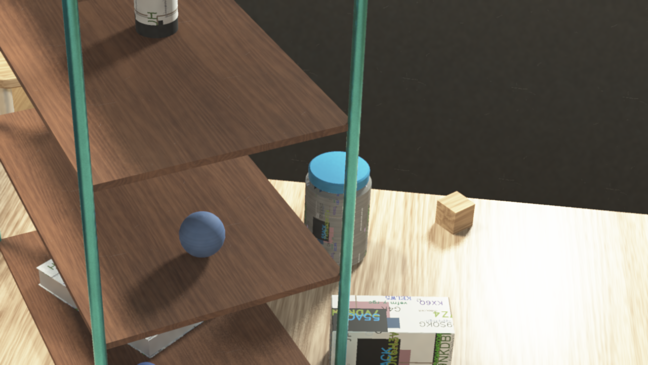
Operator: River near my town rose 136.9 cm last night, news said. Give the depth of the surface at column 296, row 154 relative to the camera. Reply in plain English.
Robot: Looks like 211.4 cm.
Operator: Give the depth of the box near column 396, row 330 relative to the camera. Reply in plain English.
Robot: It's roughly 135 cm from the lens.
